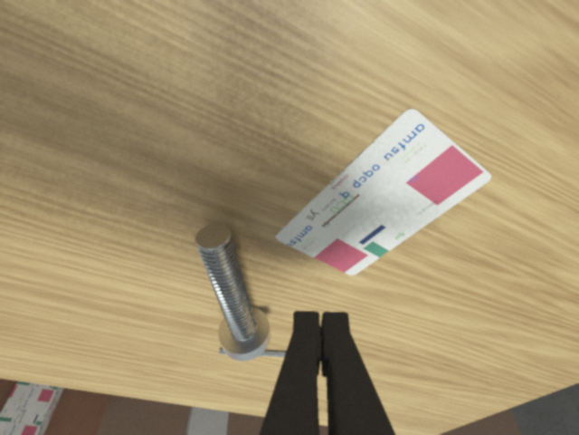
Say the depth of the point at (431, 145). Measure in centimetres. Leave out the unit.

13.6

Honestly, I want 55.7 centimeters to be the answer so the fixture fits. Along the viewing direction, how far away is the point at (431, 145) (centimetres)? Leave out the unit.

13.6

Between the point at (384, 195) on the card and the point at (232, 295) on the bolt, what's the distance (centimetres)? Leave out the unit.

8.6

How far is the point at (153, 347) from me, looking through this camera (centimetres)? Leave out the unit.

25.2

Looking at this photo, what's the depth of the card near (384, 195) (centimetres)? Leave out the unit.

15.3

